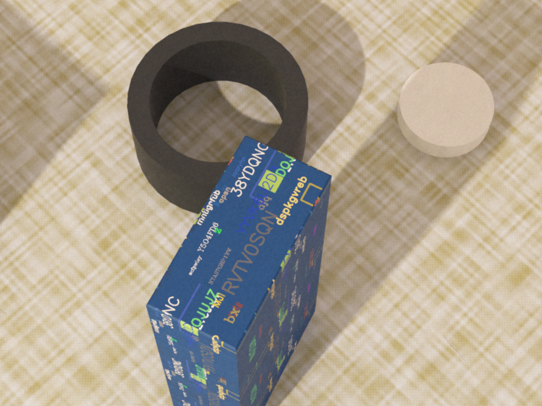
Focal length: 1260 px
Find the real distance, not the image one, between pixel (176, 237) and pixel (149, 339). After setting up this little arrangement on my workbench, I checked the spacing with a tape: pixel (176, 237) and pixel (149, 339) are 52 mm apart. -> 52 mm.
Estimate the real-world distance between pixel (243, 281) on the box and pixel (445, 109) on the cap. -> 221 mm.
